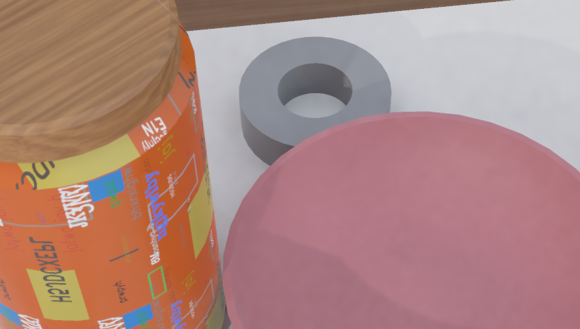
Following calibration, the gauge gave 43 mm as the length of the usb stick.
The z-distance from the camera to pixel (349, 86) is 474 mm.
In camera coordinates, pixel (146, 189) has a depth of 309 mm.
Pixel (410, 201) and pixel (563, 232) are 61 mm apart.
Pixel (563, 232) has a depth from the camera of 418 mm.
